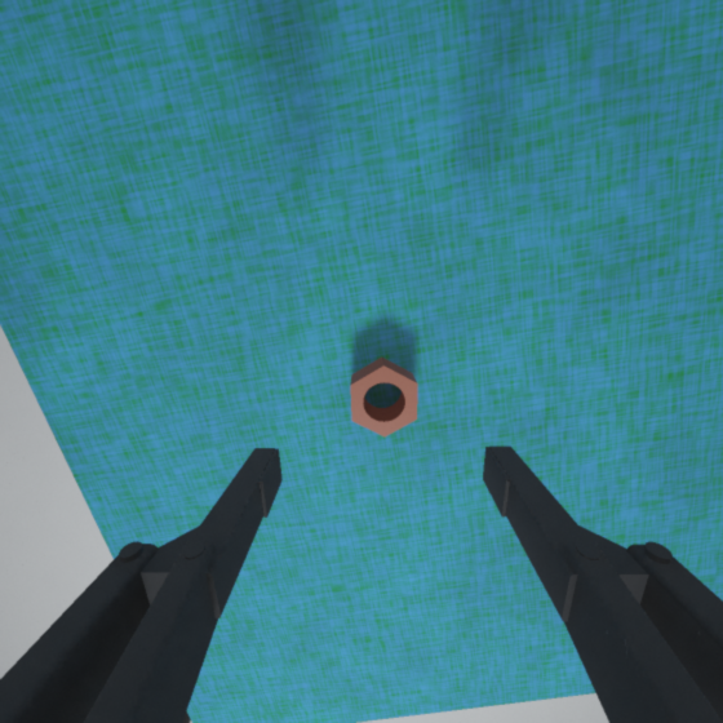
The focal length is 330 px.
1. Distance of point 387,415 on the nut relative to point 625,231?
17.1 cm.
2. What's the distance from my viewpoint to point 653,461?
22.2 cm.
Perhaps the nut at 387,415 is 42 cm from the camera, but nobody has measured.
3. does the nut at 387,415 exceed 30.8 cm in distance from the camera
No.
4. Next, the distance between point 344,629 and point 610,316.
30 cm.
